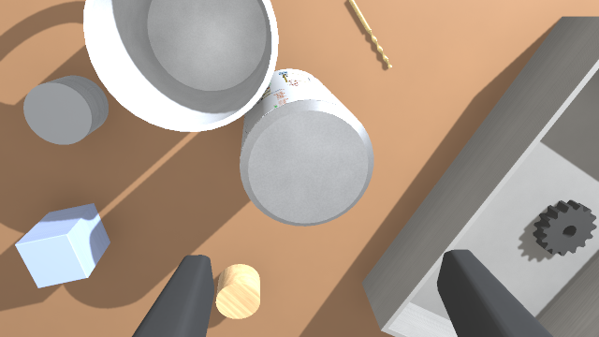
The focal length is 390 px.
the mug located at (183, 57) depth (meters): 0.27
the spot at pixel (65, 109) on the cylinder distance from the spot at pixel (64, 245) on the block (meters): 0.09
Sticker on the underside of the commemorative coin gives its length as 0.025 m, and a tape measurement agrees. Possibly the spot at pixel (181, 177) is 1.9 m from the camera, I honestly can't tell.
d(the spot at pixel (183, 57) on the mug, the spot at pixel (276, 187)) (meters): 0.14
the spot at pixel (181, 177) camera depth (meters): 0.31
